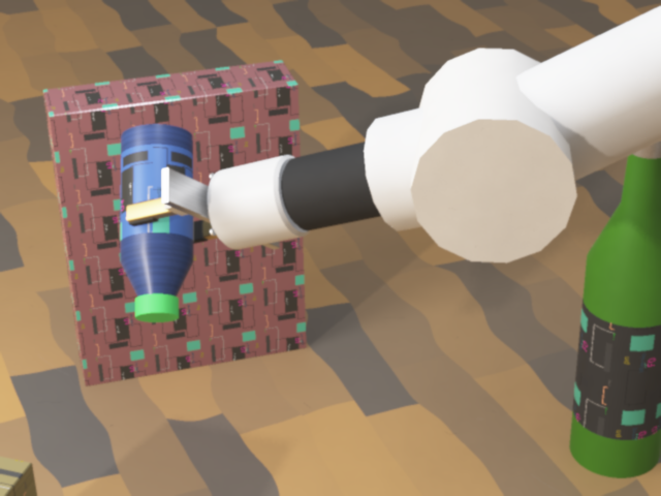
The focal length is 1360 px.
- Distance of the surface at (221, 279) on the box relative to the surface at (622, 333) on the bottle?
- 372 millimetres.
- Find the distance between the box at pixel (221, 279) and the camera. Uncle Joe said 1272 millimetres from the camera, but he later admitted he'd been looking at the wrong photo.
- 1230 millimetres.
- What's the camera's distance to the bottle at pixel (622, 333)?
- 1053 millimetres.
